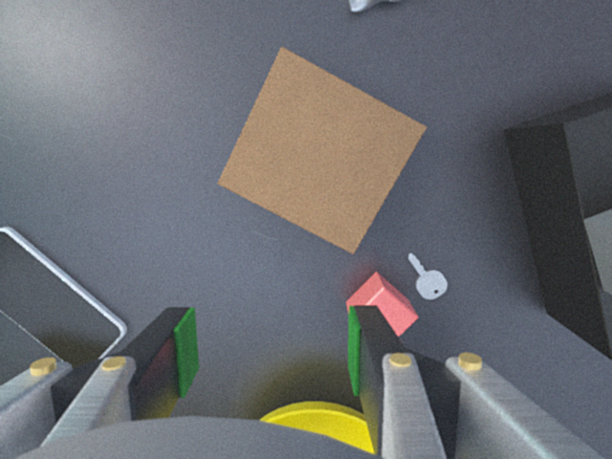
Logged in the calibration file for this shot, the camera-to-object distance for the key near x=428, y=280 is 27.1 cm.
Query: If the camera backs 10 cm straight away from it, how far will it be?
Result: 37.1 cm
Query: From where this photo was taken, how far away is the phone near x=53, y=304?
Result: 28 cm
